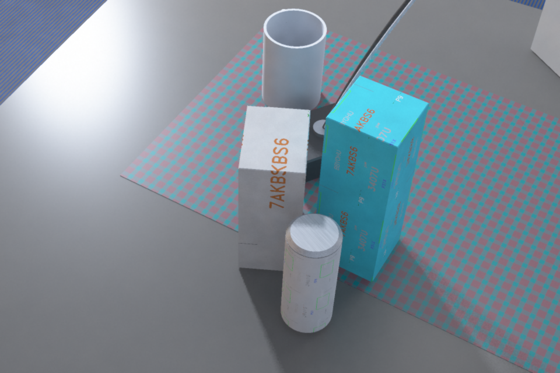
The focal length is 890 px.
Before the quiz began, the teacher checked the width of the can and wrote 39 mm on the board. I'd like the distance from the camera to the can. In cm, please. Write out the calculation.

Physical span = 3.9 cm (your figure)
Edges: (283, 269), (337, 276)
Span in the image = sqrt((337 - 283)**2 + (276 - 269)**2) = 54 px
Depth = focal length * physical span / span in the image = 890 * 3.9 / 54 = 64.3 cm
